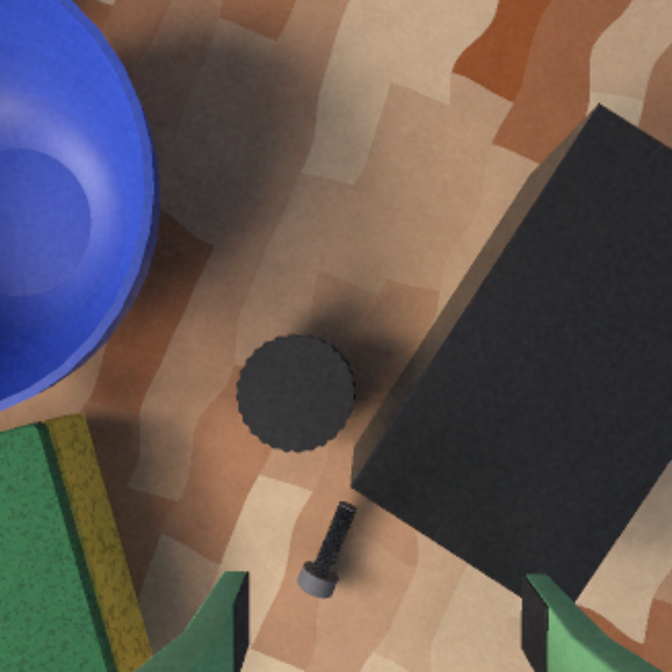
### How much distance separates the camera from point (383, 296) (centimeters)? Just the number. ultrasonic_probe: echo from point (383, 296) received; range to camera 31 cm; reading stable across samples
31

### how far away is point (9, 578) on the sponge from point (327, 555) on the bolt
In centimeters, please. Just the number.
14.8

